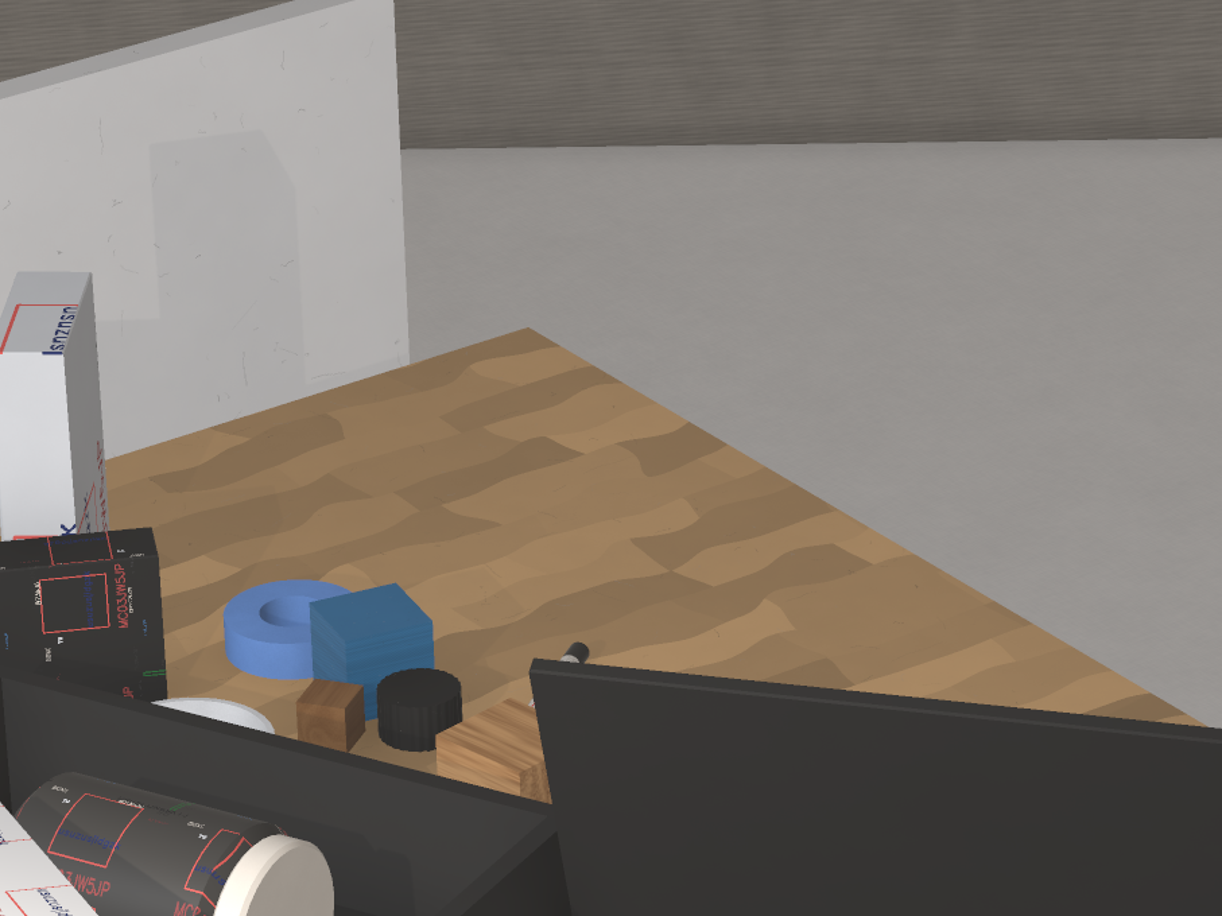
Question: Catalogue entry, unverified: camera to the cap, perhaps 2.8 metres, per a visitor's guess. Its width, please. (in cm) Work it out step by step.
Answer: Distance ≈ 289.1 cm
Edges: (377, 709), (461, 709)
Span in the image = 461 - 377 = 84 px
Focal length ≈ 6310 px
Physical span = distance * span in the image / focal length = 289.1 * 84 / 6310 = 3.8 cm
